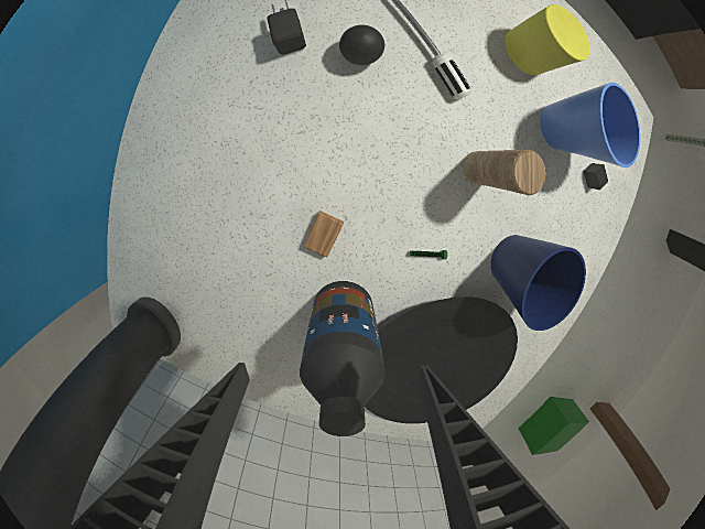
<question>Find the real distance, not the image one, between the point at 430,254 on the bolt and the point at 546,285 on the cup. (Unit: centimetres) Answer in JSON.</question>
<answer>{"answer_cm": 14.6}</answer>
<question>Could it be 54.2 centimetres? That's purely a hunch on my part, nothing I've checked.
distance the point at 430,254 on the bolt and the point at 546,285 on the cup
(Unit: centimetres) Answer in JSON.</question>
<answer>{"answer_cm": 14.6}</answer>
